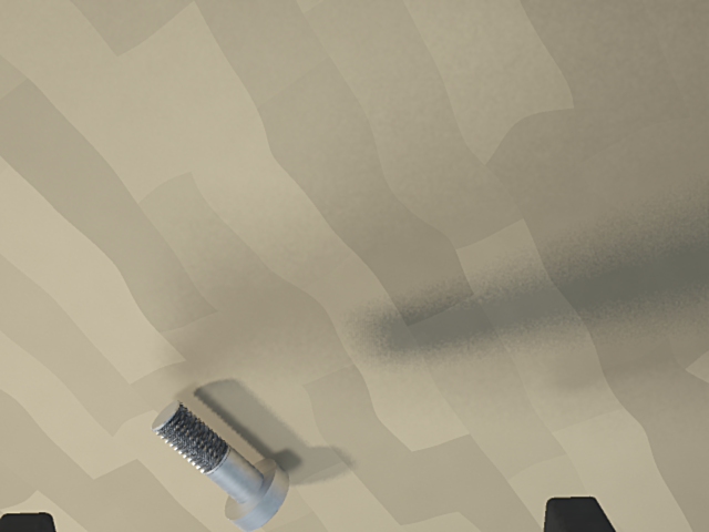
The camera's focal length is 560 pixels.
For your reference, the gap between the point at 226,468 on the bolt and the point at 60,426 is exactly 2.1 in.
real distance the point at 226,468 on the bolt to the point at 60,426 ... 2.1 in
